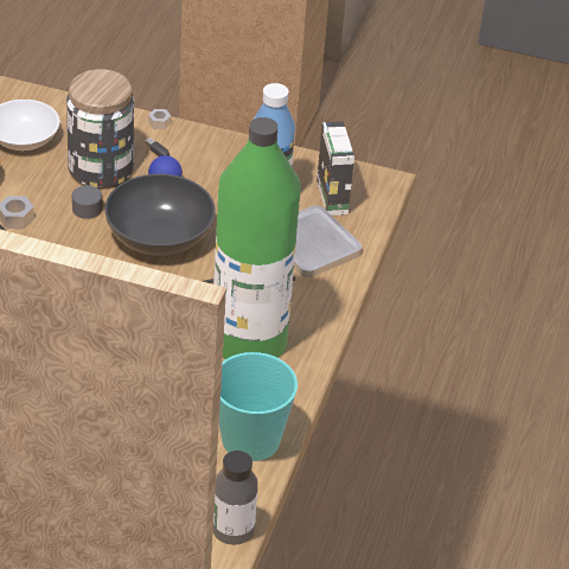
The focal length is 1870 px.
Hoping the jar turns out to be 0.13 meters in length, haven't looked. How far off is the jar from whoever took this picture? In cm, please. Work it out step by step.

Physical size ≈ 14.6 cm
Edge pixels: (100, 69), (100, 186)
Size in the image = 186 - 69 = 117 px
Distance from the camera = focal length · physical size / size in the image = 1870 · 14.6 / 117 = 233.4 cm
